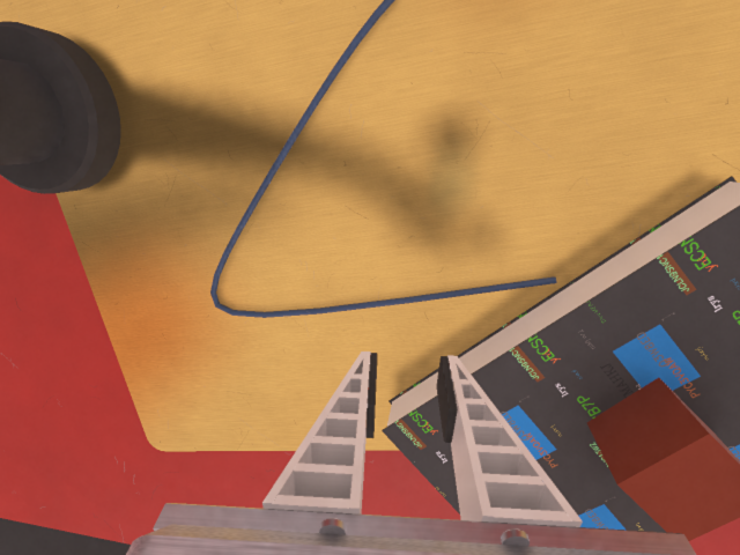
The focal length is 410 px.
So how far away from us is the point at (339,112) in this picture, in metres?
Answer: The distance from the camera to the point at (339,112) is 0.217 m.
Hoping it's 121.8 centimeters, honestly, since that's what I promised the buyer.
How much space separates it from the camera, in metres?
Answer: The point at (339,112) has a depth from the camera of 0.217 m.
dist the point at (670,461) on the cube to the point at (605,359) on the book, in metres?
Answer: The direct distance between the point at (670,461) on the cube and the point at (605,359) on the book works out to 0.05 m.
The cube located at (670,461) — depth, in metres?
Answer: The camera is separated from the cube located at (670,461) by 0.168 m.
